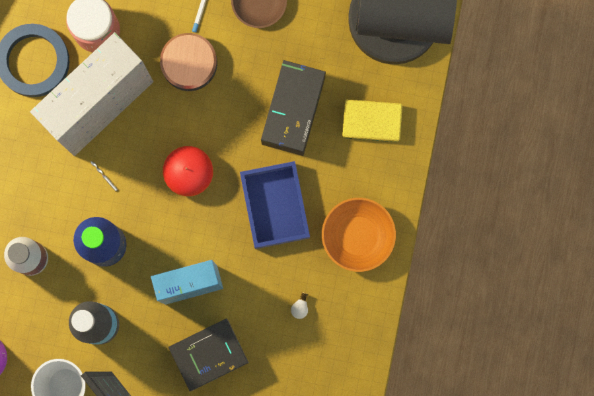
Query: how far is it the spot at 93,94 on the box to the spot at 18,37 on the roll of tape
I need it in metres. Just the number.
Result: 0.26
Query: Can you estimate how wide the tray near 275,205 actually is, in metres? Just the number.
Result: 0.08
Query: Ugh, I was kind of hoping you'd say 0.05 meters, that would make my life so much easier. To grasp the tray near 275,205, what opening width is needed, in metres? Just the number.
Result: 0.08
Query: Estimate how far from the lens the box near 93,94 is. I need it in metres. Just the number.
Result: 2.86
